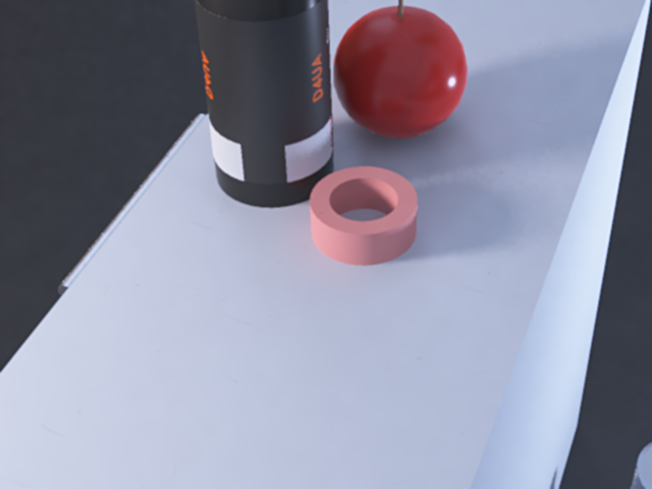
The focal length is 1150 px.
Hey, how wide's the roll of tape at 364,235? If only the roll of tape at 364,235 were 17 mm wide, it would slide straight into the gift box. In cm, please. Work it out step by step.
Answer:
Distance ≈ 52.6 cm
Edges: (311, 215), (416, 215)
Size in the image = 416 - 311 = 105 px
Actual size = distance × size in the image / focal length = 52.6 × 105 / 1150 = 4.8 cm
